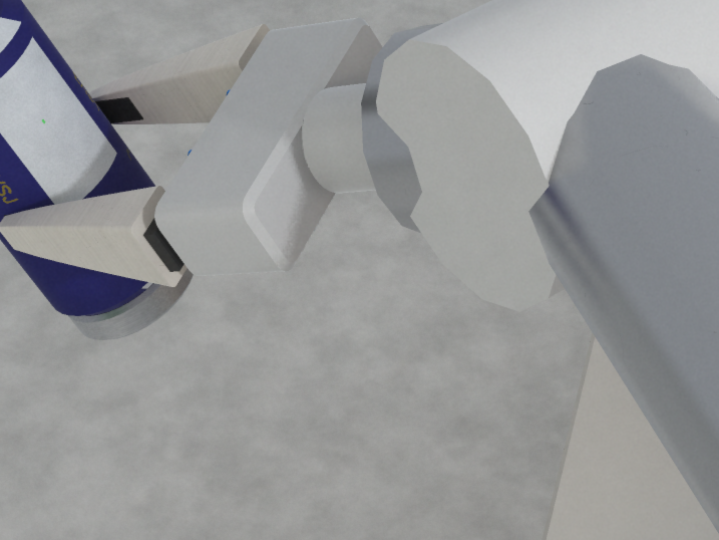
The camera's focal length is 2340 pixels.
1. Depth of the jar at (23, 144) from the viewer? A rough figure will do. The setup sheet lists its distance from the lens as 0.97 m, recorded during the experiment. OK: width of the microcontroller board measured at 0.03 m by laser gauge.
0.97 m.
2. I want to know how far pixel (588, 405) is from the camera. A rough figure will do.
1.08 m.
